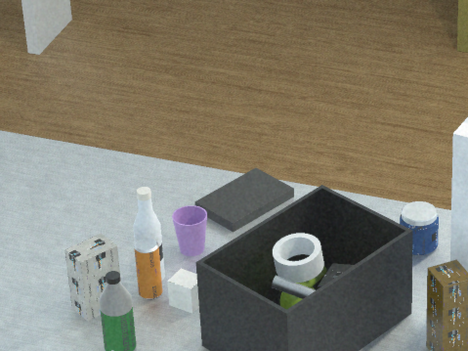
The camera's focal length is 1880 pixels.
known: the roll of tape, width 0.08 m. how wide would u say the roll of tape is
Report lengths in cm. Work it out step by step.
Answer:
Actual span = 8.0 cm (given)
There's nothing to calculate: the width is 8.0 cm.
